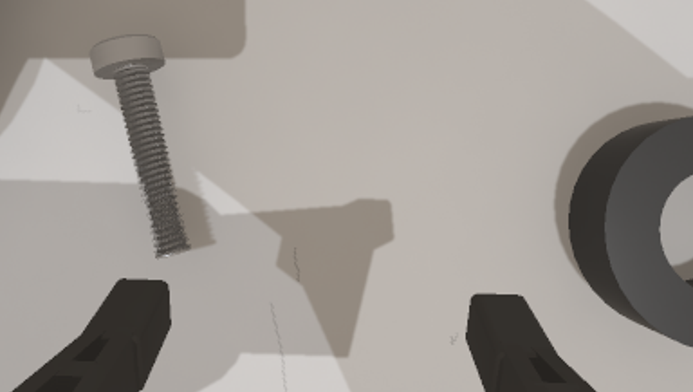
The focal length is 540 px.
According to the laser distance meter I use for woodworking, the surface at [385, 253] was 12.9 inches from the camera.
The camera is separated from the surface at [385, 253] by 12.9 inches.
